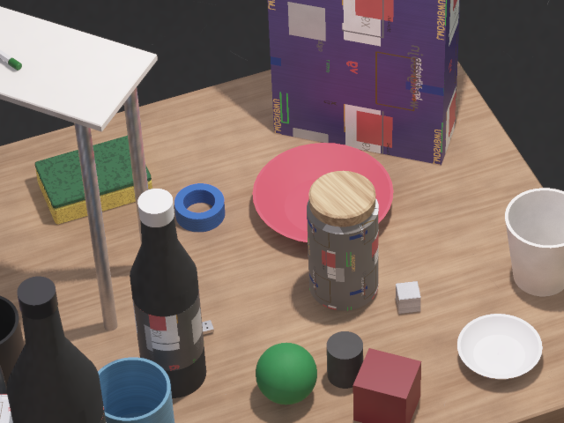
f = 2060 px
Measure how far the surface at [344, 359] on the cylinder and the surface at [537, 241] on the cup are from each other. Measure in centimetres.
25
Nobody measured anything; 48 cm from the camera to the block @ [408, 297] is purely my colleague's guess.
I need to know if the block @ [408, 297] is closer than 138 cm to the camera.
no
